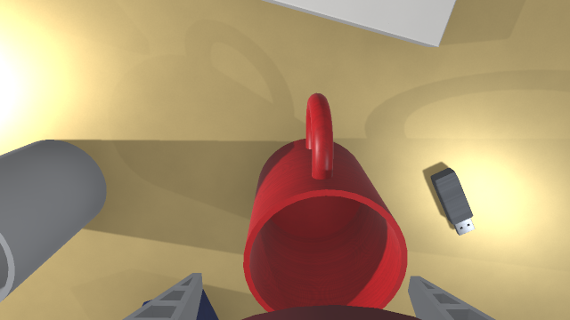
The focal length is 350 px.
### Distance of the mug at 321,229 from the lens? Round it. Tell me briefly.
The camera is separated from the mug at 321,229 by 26cm.

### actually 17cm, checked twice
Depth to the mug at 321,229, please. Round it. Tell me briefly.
The depth at the mug at 321,229 is 17cm.

